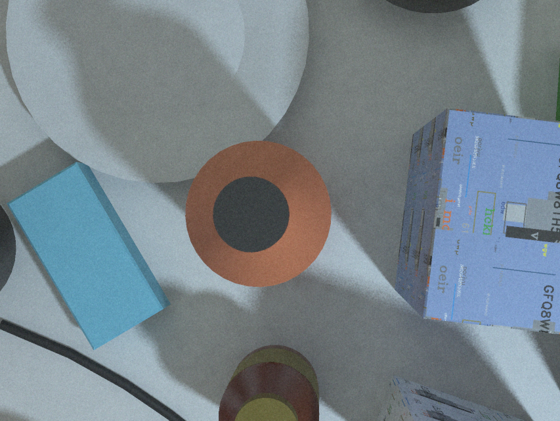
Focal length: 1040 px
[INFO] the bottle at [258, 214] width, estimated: 2.5 inches
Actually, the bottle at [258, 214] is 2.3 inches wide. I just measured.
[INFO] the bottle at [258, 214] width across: 2.3 inches
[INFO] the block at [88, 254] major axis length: 3.3 inches
